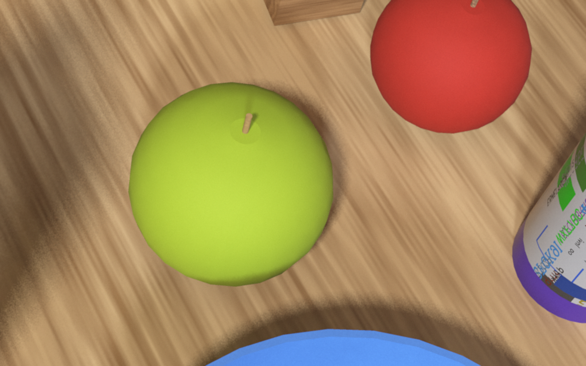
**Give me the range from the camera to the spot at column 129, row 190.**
around 0.459 m

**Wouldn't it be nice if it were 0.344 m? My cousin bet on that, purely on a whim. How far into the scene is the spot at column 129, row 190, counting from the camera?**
around 0.459 m

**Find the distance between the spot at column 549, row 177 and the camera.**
around 0.549 m

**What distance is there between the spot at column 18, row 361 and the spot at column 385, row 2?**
around 0.267 m

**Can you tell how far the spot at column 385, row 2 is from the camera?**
around 0.591 m

